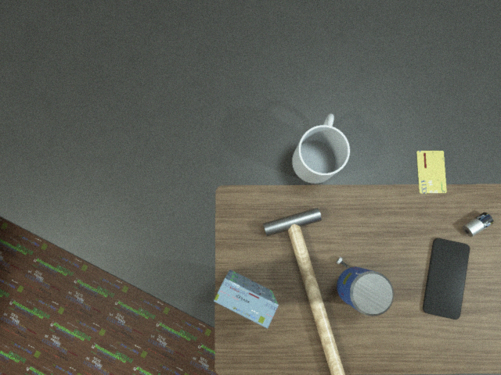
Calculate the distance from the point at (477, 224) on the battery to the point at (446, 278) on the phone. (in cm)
around 11.9 centimetres
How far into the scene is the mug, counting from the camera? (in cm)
around 81.5 centimetres
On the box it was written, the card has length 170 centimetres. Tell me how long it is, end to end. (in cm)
I think there's been a mix-up: it looks like 8.4 centimetres, not 170 centimetres.
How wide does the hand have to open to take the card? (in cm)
around 5.3 centimetres
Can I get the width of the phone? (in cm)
around 7.2 centimetres
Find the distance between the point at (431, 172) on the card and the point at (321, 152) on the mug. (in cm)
around 22.4 centimetres
